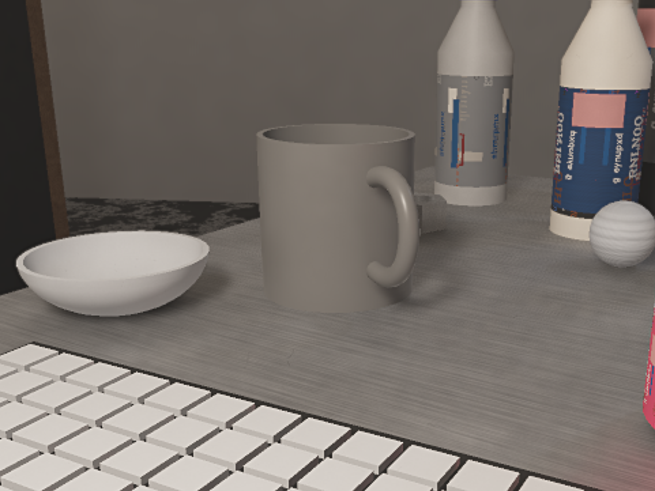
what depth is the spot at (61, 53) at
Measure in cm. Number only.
394.1
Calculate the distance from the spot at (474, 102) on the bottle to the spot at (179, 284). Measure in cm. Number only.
31.7
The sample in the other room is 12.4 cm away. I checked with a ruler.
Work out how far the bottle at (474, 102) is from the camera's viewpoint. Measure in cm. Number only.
62.9
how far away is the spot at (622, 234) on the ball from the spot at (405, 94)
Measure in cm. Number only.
331.9
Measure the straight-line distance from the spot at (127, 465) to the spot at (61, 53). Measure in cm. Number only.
398.8
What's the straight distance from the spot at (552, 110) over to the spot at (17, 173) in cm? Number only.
272.6
